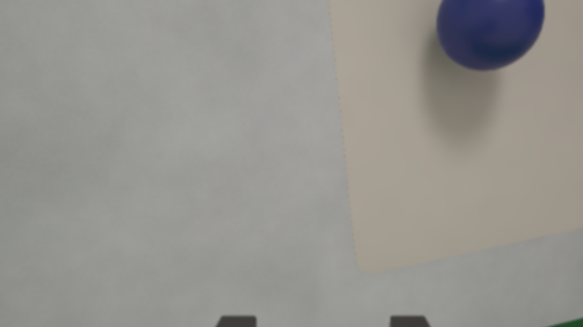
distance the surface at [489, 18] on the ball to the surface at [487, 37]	0.7 cm.
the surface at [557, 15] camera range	18.2 cm.
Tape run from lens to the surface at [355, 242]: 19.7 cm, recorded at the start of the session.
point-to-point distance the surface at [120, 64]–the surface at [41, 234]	8 cm.
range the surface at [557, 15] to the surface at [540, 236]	12.2 cm.
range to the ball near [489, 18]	14.2 cm.
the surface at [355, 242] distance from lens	19.7 cm.
